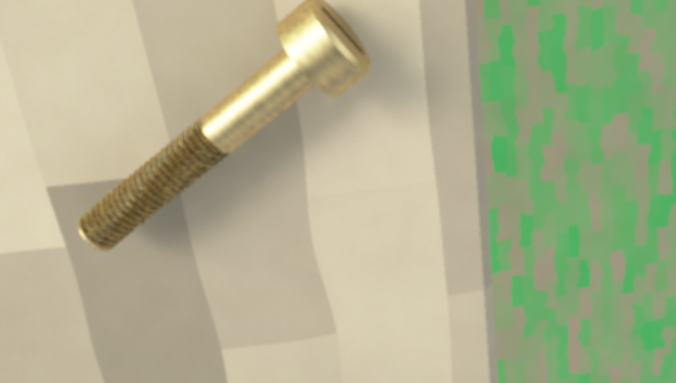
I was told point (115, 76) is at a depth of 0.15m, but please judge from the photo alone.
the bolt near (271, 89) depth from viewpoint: 0.15m.
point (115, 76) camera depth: 0.16m.
